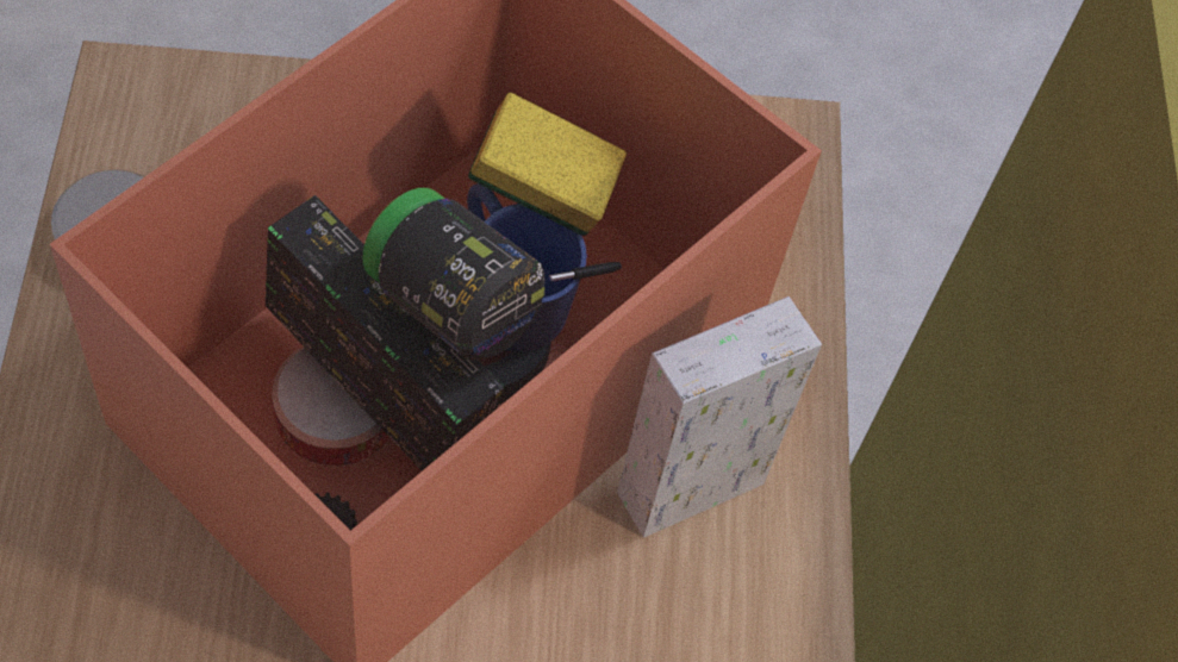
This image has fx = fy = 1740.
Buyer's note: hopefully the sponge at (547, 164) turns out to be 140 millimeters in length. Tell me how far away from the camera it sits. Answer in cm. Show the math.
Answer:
Actual size ≈ 9.0 cm
Opposite edges: (486, 134), (609, 195)
Apparent size = √((609 - 486)² + (195 - 134)²) = 137 px
Depth = focal length · actual size / apparent size = 1740 · 9.0 / 137 = 114.3 cm
